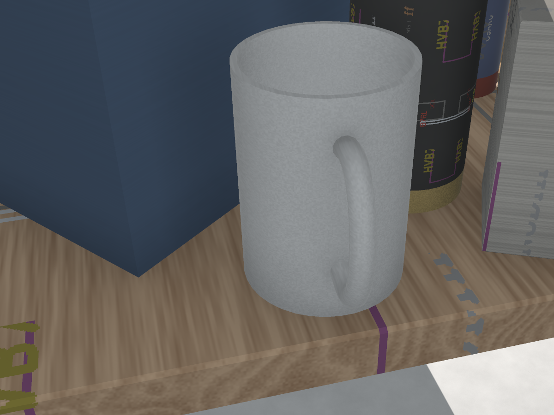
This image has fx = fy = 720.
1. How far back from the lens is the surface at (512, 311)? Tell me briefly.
Approximately 0.336 m.
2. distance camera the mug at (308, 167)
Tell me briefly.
I'd say 0.285 m.
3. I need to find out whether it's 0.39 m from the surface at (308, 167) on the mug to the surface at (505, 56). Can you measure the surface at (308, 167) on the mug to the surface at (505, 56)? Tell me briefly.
I get 0.13 m.
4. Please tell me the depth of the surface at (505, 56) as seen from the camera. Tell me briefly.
Around 0.349 m.
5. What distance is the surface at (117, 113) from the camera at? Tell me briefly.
I'd say 0.309 m.
